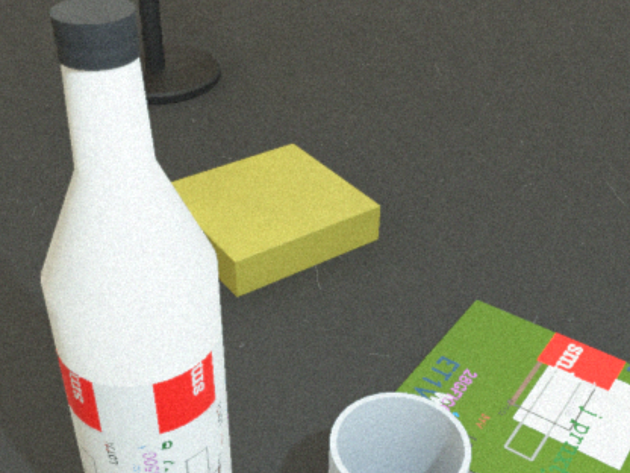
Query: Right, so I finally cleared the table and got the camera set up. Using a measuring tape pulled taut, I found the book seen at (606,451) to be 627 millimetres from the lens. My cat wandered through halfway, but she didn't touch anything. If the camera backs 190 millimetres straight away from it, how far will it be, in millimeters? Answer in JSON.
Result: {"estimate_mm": 817}
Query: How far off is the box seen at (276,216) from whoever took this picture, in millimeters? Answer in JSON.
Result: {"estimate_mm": 836}
